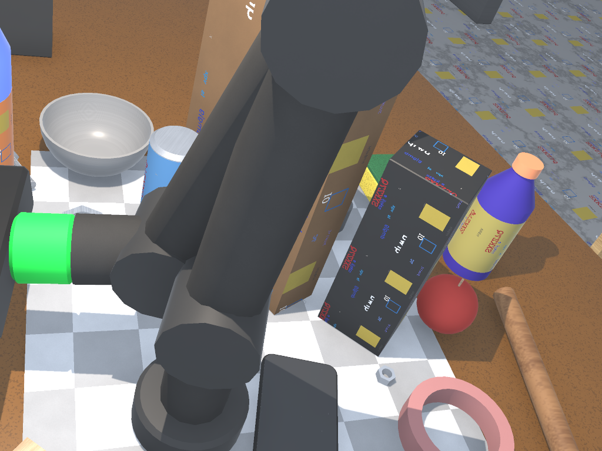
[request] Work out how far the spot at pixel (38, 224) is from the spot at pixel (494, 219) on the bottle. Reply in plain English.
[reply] From the spot at pixel (494, 219) on the bottle to the spot at pixel (38, 224) it is 47.4 cm.
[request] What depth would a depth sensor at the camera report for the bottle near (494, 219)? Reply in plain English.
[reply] The bottle near (494, 219) is at a depth of 71.5 cm.
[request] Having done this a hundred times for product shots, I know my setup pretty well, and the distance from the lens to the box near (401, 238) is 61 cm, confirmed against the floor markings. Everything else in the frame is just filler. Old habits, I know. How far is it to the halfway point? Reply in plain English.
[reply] It works out to 30.5 cm.
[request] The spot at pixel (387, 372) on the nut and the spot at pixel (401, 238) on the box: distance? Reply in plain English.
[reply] As the crow flies, the spot at pixel (387, 372) on the nut to the spot at pixel (401, 238) on the box is 16.3 cm.
